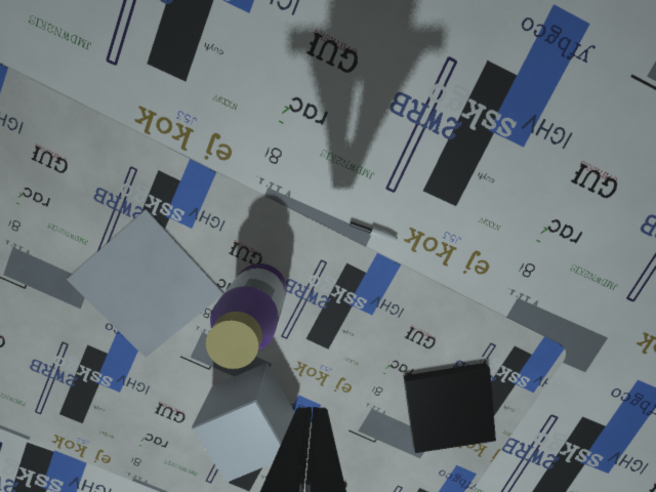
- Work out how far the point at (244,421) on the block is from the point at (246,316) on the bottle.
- roughly 10.5 centimeters
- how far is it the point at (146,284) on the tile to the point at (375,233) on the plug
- roughly 19.2 centimeters
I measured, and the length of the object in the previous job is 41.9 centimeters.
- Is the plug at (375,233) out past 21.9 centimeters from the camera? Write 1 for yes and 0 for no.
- 1
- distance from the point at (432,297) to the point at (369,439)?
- roughly 14.6 centimeters
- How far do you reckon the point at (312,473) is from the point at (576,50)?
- roughly 32.4 centimeters
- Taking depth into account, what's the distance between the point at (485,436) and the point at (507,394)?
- roughly 4.2 centimeters
